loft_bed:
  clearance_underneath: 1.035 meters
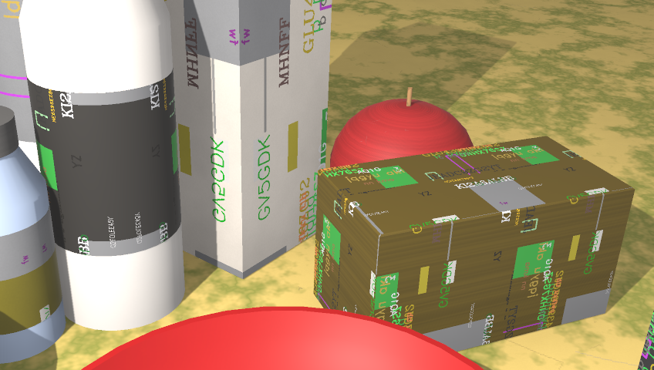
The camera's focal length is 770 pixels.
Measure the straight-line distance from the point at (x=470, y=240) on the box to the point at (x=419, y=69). roughly 0.419 meters
